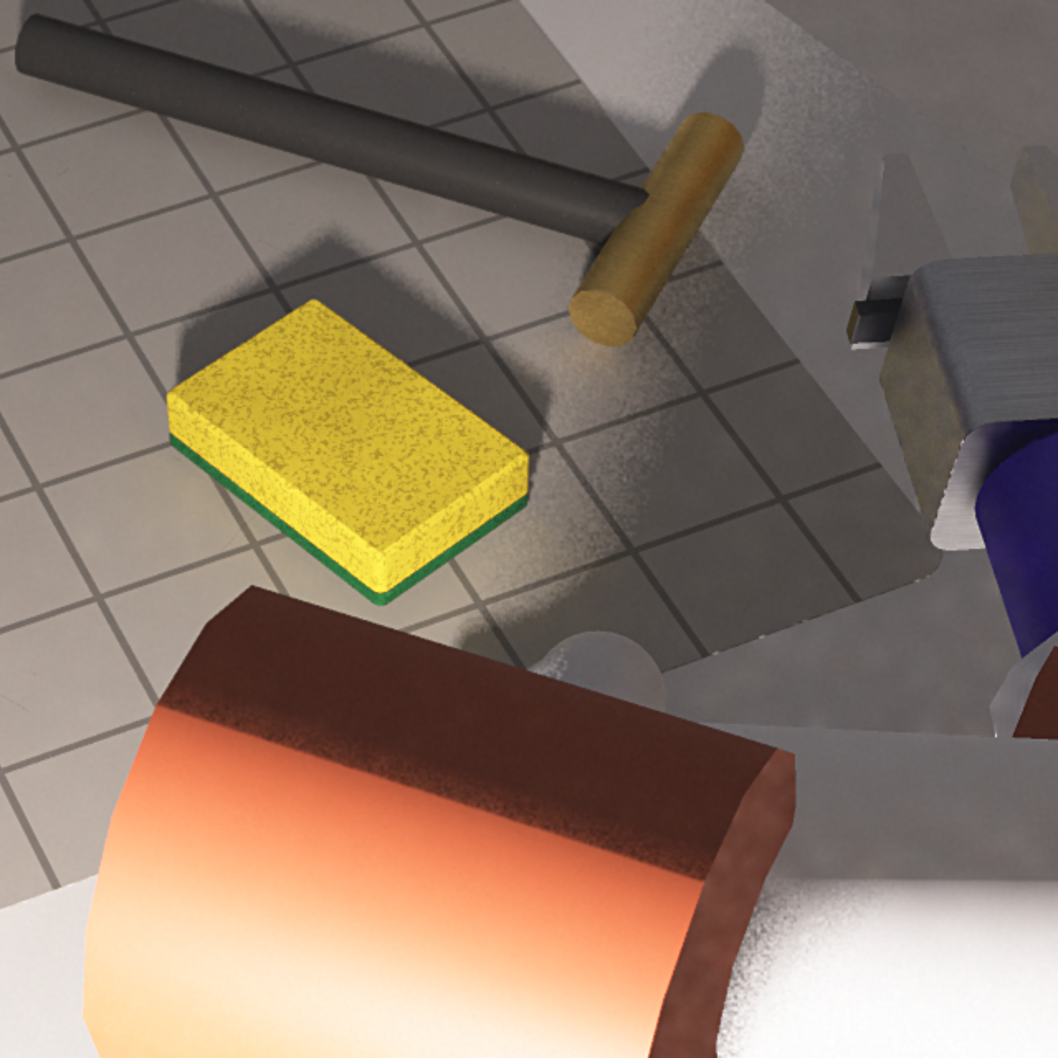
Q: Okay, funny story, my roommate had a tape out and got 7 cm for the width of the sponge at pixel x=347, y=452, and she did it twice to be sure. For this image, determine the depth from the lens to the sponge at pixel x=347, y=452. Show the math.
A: Actual size = 7.0 cm, as given
Edges: (281, 532), (410, 368)
Size in the image = sqrt((410 - 281)^2 + (532 - 368)^2) = 209 px
Focal length ≈ 3640 px
Depth = focal length * actual size / size in the image = 3640 * 7.0 / 209 = 121.9 cm
